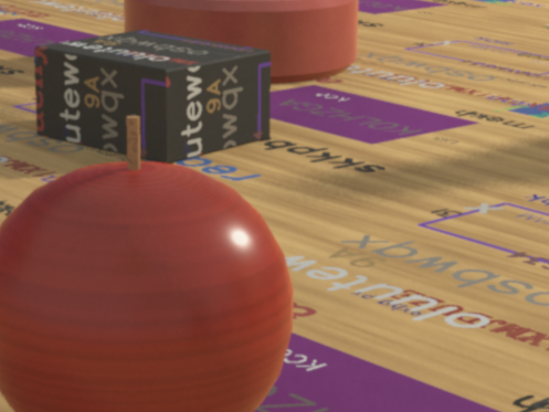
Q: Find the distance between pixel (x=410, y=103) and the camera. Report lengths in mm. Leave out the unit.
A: 679
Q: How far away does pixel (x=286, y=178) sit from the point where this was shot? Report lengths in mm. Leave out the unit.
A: 558
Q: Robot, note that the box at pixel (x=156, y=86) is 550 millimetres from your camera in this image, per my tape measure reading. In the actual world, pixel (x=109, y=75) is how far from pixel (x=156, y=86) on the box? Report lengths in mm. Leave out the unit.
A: 21
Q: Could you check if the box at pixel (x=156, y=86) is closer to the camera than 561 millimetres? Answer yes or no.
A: Yes
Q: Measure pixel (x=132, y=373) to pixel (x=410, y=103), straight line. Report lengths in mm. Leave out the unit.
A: 374
